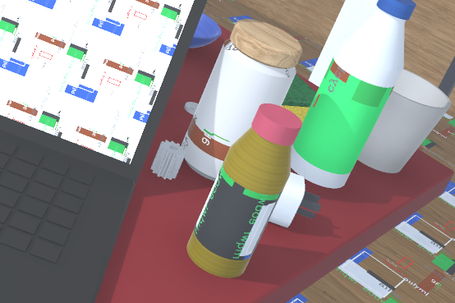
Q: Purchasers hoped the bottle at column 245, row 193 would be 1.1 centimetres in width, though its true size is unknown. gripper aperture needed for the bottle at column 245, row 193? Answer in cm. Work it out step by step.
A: Depth: about 56.8 cm
Edges: (217, 176), (276, 204)
Apparent size = sqrt((276 - 217)^2 + (204 - 176)^2) = 65 px
Focal length: about 880 px
Physical size = depth * apparent size / focal length = 56.8 * 65 / 880 = 4.2 cm
